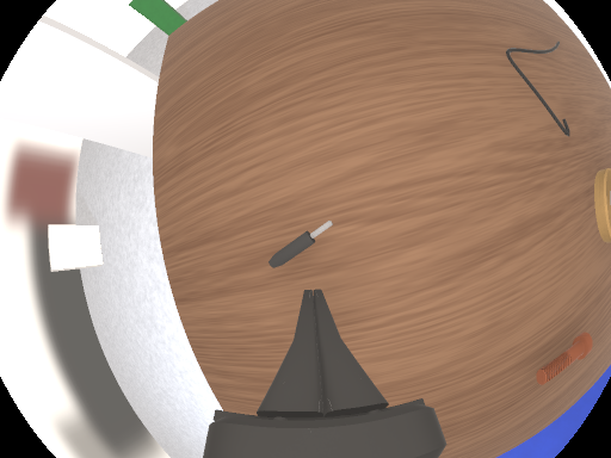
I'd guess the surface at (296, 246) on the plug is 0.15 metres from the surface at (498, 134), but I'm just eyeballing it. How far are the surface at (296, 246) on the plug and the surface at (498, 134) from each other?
approximately 0.2 metres
